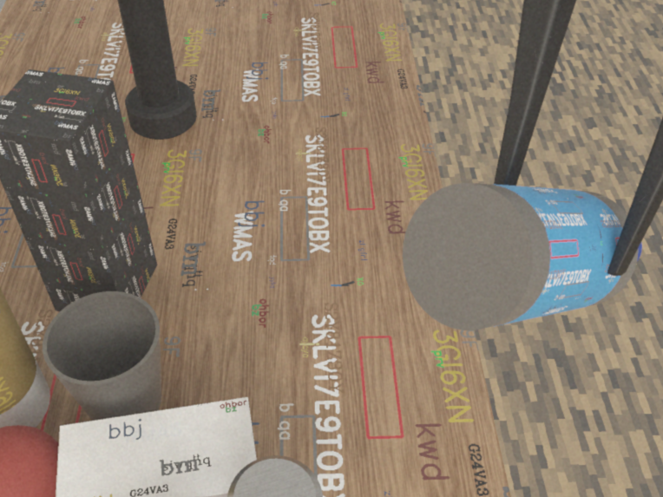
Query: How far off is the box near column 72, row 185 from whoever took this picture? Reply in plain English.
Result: The distance from the camera to the box near column 72, row 185 is 52.4 cm.
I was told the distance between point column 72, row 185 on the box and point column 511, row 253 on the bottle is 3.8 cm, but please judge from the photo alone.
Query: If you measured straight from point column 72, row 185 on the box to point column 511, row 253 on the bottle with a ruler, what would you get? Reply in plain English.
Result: In the real scene, point column 72, row 185 on the box and point column 511, row 253 on the bottle are separated by 35.5 cm, point to point.
